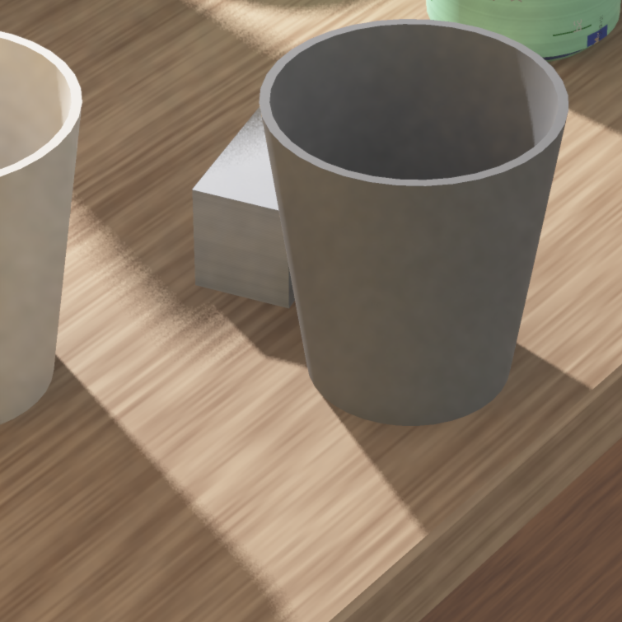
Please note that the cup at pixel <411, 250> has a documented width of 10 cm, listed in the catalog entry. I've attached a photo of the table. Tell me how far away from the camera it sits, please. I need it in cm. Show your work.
Actual size = 10.0 cm (as stated)
Edges: (285, 244), (549, 196)
Apparent size = √((549 - 285)² + (244 - 196)²) = 268 px
Focal length ≈ 3010 px
Distance = focal length · actual size / apparent size = 3010 · 10.0 / 268 = 112.3 cm
